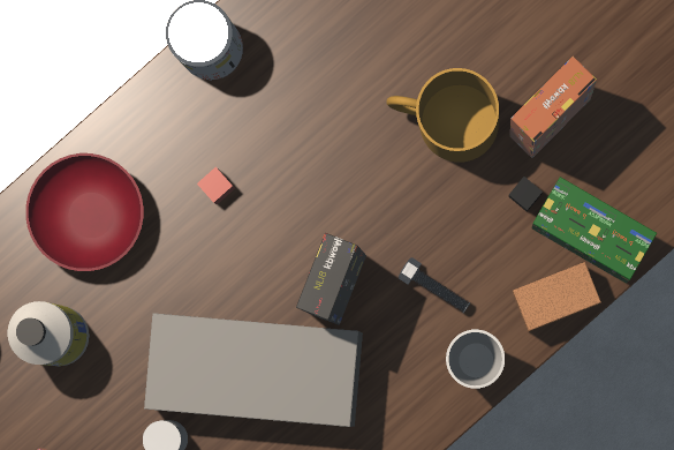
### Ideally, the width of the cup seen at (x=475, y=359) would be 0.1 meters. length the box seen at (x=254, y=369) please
0.23 meters

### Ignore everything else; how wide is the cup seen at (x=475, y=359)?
0.07 meters

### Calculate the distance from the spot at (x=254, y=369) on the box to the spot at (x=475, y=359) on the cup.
0.26 meters

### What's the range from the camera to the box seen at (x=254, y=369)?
2.42 meters

